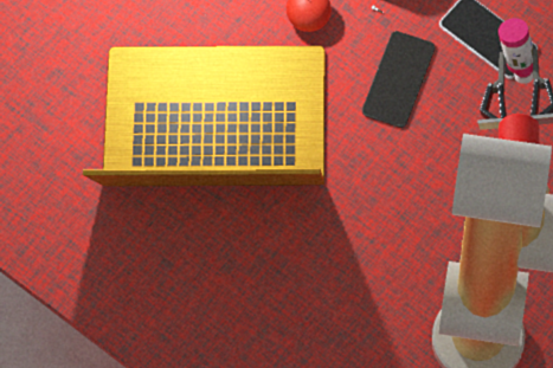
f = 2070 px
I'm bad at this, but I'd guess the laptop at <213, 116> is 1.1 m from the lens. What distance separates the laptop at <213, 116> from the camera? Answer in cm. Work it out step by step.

Actual size ≈ 35.5 cm
Edges: (105, 116), (323, 116)
Size in pixels = 323 - 105 = 218 px
Depth = focal length × actual size / size in pixels = 2070 × 35.5 / 218 = 337.1 cm
